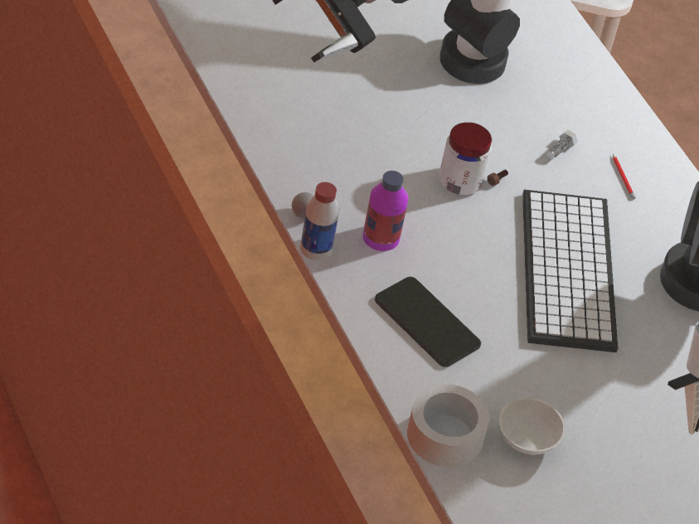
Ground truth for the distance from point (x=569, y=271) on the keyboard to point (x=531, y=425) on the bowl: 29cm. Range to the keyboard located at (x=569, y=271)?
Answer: ~297cm
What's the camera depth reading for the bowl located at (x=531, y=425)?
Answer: ~278cm
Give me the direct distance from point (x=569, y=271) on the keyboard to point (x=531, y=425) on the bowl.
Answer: 29cm
